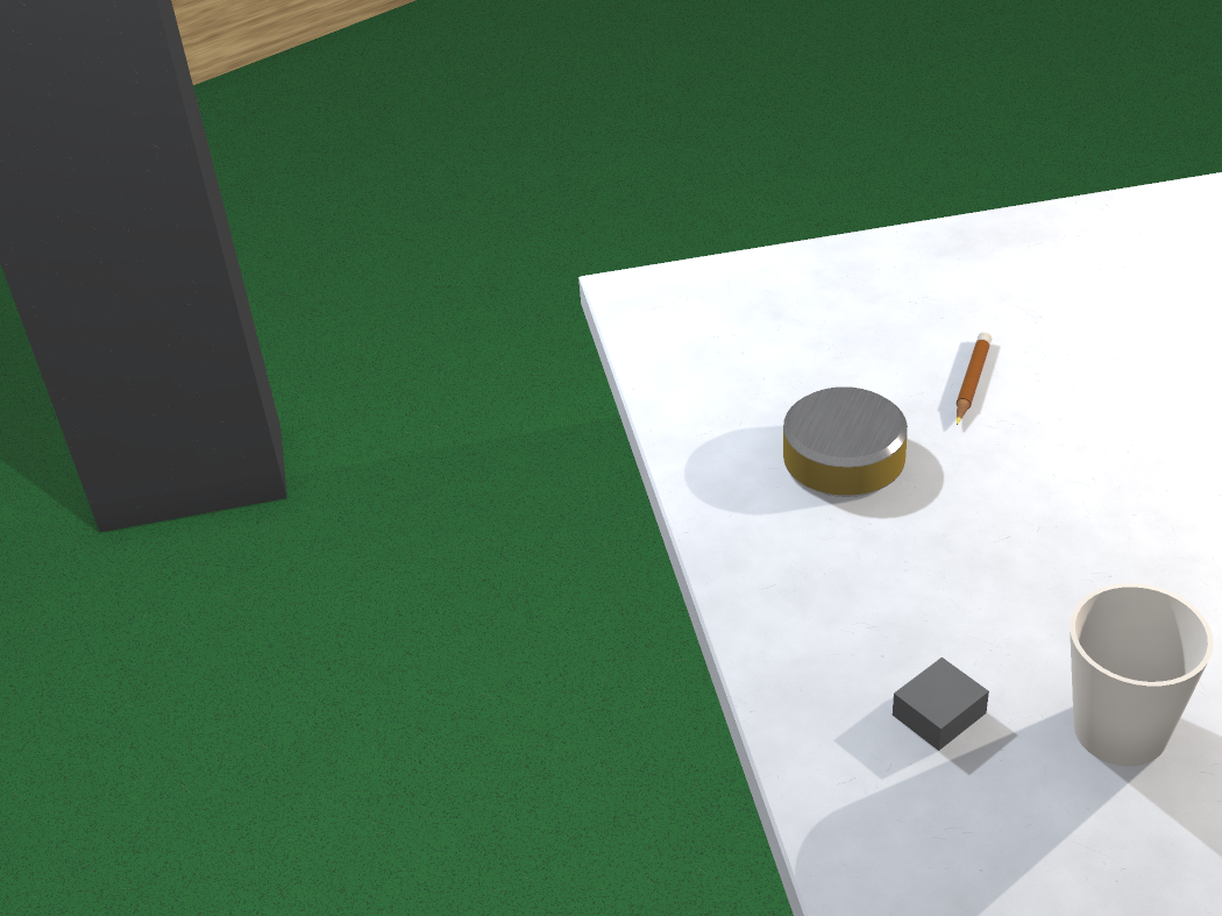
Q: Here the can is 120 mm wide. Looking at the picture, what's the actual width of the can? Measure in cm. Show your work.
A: True size = 12.0 cm (given)
Answer: 12.0 cm
